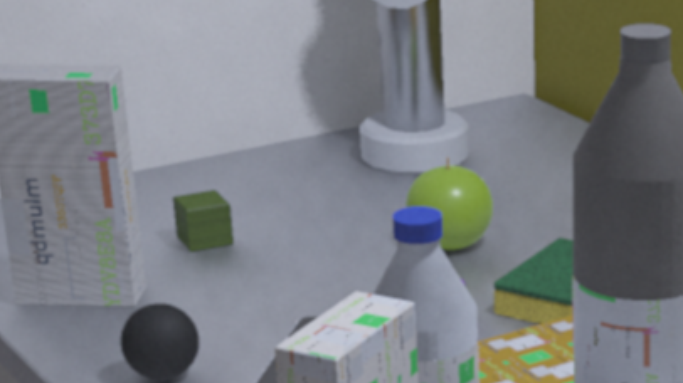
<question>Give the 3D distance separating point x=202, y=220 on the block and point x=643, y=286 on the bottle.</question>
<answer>601 millimeters</answer>
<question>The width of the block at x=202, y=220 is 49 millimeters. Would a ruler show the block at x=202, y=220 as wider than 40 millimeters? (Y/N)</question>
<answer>Y</answer>
